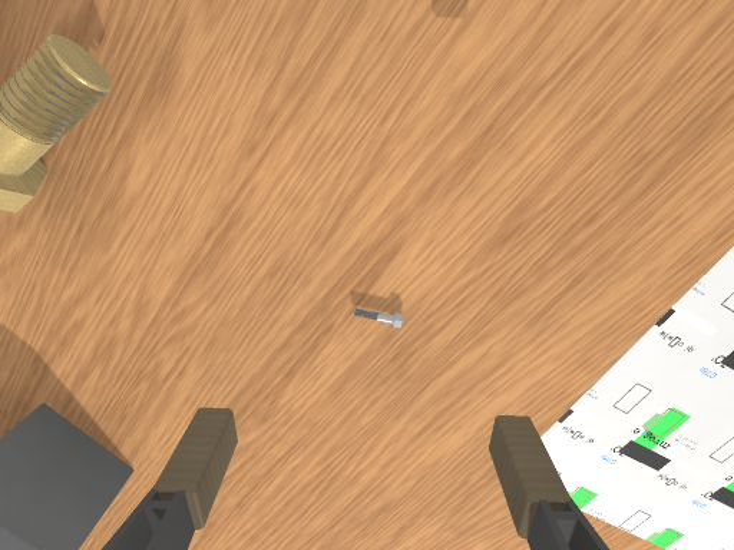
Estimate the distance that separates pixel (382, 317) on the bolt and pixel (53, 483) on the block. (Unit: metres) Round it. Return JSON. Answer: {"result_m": 0.18}
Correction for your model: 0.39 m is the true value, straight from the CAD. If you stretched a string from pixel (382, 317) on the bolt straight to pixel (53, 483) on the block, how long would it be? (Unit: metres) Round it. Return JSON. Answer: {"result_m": 0.39}
